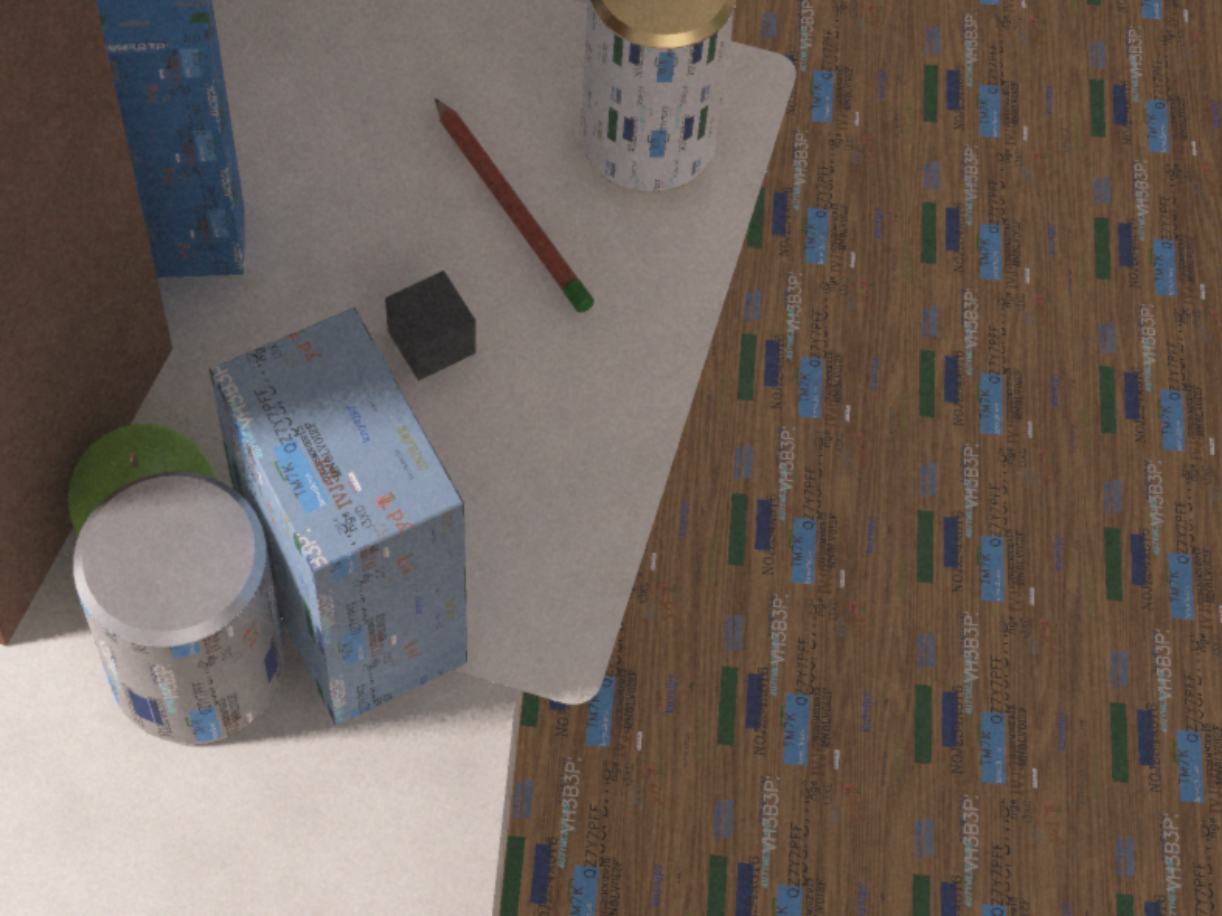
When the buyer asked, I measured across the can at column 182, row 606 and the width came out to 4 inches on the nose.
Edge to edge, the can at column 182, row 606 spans 4 inches.
